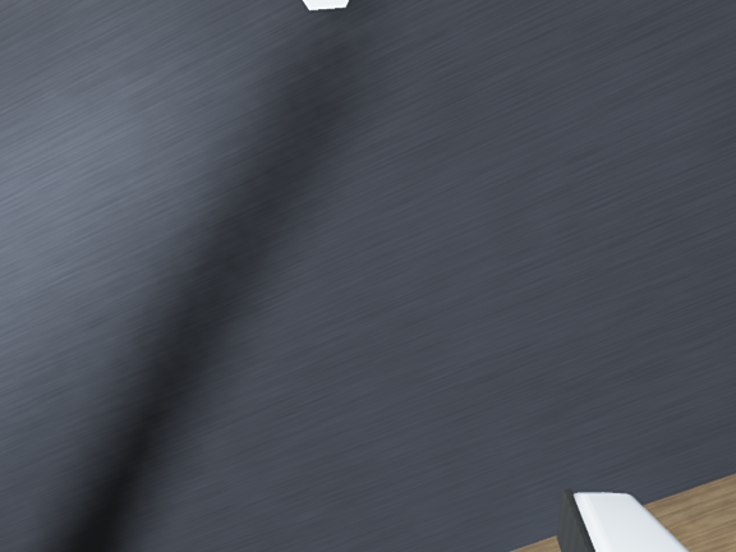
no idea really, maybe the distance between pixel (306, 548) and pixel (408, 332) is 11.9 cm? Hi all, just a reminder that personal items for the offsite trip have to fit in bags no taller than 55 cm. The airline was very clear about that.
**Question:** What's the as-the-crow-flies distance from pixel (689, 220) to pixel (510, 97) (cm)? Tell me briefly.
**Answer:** Straight-line distance, pixel (689, 220) to pixel (510, 97): 10.7 cm.

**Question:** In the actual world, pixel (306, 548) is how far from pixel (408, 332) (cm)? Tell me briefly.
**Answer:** A straight line from pixel (306, 548) to pixel (408, 332) would be 15.4 cm long.

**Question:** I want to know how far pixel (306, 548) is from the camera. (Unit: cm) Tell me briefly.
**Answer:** The depth of pixel (306, 548) is 43.2 cm.

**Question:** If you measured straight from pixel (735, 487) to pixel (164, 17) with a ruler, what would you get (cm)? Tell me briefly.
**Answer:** Taking depth into account, pixel (735, 487) and pixel (164, 17) are 123.3 cm apart.

